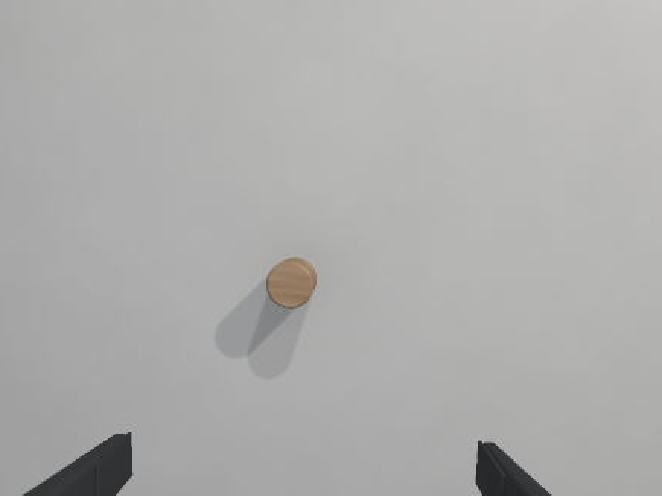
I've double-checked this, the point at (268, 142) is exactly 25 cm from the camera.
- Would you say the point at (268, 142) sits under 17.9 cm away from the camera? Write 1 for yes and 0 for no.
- 0
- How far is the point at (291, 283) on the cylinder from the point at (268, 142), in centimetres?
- 7.6 cm
